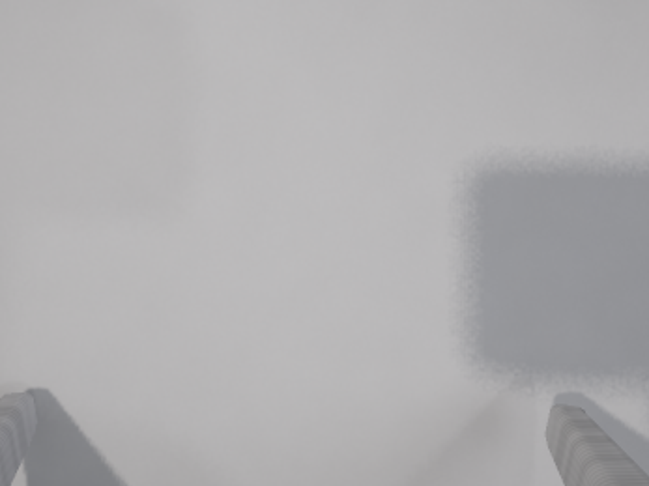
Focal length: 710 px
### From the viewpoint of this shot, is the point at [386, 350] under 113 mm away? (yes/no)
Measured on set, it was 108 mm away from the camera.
Yes

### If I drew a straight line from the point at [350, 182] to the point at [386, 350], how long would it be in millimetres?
26 mm

